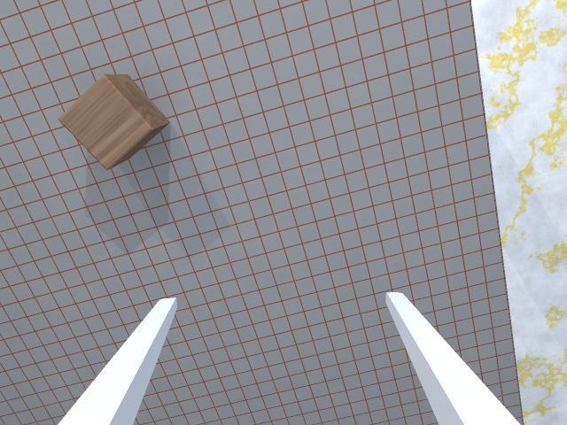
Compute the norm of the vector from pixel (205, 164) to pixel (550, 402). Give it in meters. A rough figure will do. 1.3
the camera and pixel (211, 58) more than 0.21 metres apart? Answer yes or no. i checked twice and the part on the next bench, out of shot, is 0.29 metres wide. yes
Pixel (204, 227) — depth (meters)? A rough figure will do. 0.3
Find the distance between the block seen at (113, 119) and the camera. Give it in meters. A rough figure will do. 0.23
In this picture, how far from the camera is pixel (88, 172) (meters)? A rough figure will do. 0.28
